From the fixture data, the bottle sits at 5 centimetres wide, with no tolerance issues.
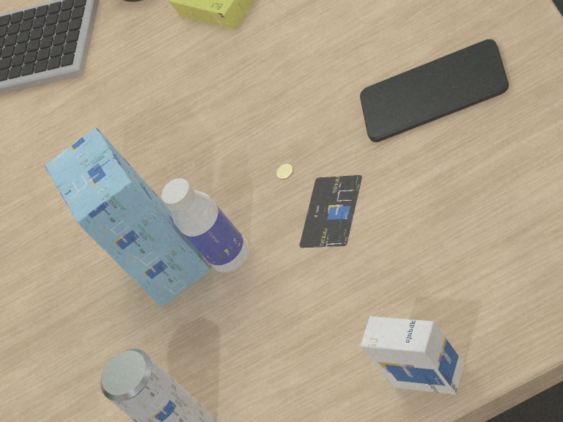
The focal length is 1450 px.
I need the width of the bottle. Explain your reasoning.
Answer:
True size = 5.0 cm (as stated)
There's nothing to calculate: the width is 5.0 cm.
